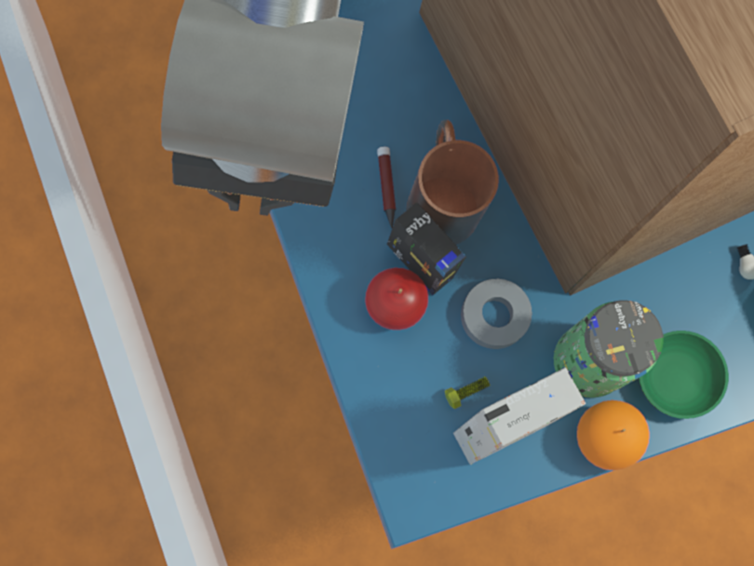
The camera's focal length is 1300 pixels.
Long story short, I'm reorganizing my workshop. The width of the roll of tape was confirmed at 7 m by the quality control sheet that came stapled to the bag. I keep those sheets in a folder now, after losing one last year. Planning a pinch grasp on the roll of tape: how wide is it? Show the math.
7 m can't be right, so I'll go by the picture.
Depth ≈ 131.9 cm
Endpoints: (471, 338), (521, 289)
Size in pixels = √((521 - 471)² + (338 - 289)²) = 70 px
True size = depth · size in pixels / focal length = 131.9 · 70 / 1300 = 7.1 cm
